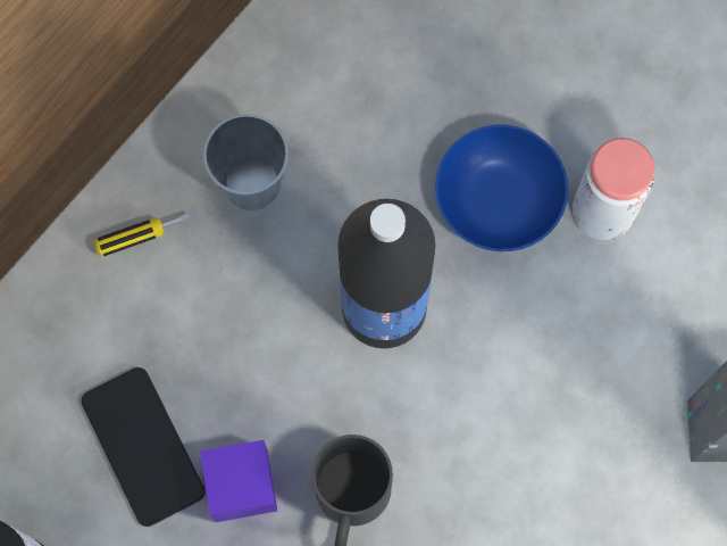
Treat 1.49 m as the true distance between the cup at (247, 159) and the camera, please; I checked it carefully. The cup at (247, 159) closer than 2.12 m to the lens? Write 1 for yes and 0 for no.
1

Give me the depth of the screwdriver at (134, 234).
about 1.46 m

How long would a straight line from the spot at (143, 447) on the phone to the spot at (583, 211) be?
about 0.42 m

